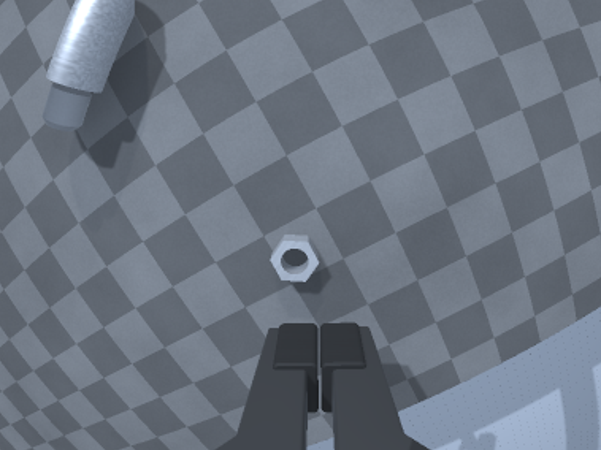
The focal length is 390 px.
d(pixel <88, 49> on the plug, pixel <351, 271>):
105 mm.
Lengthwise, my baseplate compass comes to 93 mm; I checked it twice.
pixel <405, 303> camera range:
127 mm.
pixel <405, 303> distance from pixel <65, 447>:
186 mm.
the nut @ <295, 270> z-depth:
121 mm.
